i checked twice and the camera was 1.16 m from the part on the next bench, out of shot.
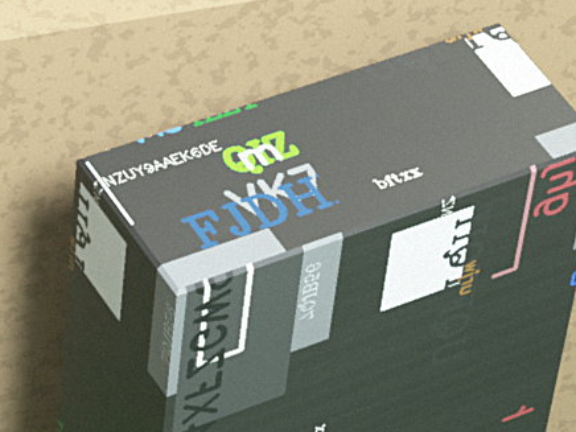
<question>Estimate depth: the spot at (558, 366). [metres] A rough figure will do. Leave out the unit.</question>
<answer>0.72</answer>
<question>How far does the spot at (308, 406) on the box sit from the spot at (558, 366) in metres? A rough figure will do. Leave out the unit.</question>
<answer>0.06</answer>
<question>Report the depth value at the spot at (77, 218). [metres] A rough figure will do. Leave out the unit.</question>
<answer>0.67</answer>
